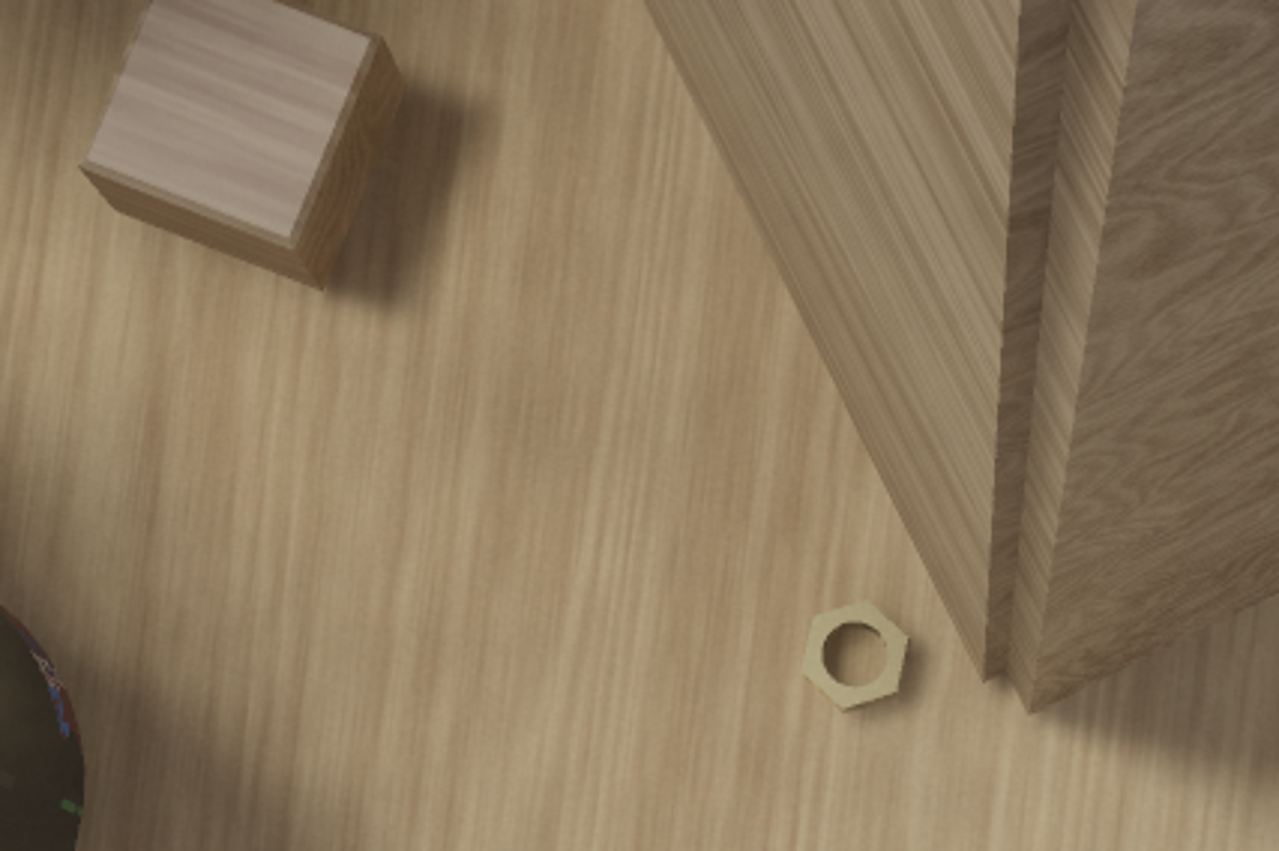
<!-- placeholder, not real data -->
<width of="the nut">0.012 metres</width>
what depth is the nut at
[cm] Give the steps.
True span ~ 1.4 cm
Endpoints: (803, 673), (906, 640)
Span in the image = sqrt((906 - 803)**2 + (673 - 640)**2) = 108 px
Focal length ~ 4810 px
Distance = focal length * true span / span in the image = 4810 * 1.4 / 108 = 62.4 cm
